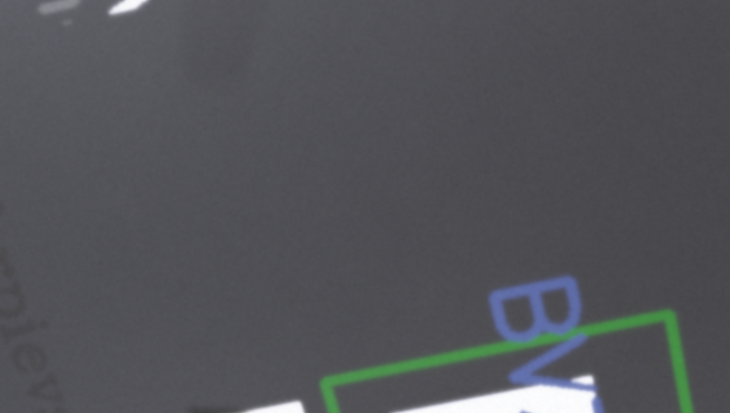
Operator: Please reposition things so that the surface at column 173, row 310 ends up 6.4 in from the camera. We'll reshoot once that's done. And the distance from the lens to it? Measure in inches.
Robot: 5.4
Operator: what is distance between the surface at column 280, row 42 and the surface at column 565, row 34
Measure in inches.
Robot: 1.5
